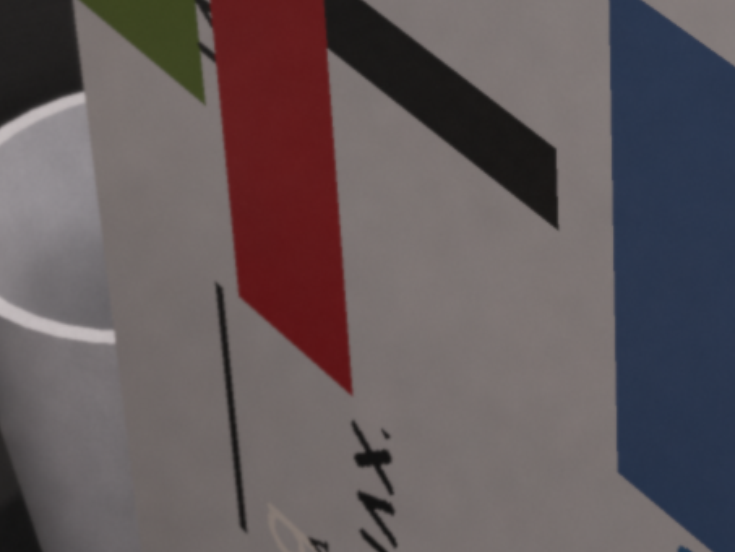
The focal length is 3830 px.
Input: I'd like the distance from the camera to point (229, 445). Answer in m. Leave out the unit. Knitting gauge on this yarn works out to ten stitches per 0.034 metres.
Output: 0.532
